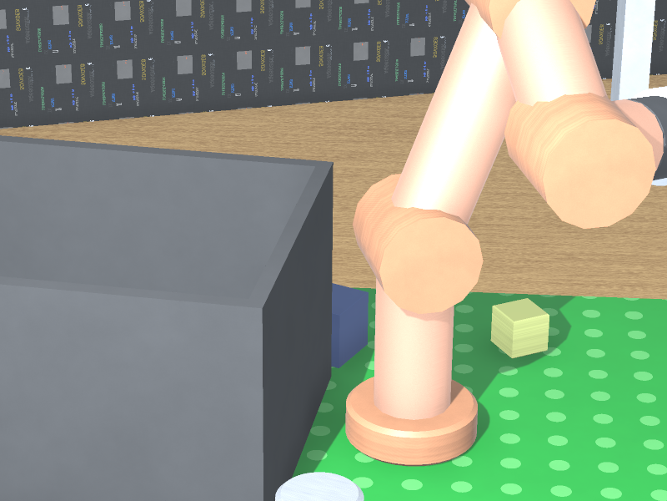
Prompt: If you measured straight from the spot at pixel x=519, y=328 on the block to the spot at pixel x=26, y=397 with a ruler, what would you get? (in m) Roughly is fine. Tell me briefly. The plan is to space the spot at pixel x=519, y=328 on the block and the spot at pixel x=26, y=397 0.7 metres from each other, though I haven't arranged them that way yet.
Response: About 0.5 metres.

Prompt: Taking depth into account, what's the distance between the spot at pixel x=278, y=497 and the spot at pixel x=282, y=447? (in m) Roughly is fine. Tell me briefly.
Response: About 0.2 metres.

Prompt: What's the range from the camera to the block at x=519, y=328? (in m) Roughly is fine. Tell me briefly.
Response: Roughly 1.9 metres.

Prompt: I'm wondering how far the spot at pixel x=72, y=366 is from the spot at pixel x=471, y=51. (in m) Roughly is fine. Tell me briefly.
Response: 0.4 metres or so.

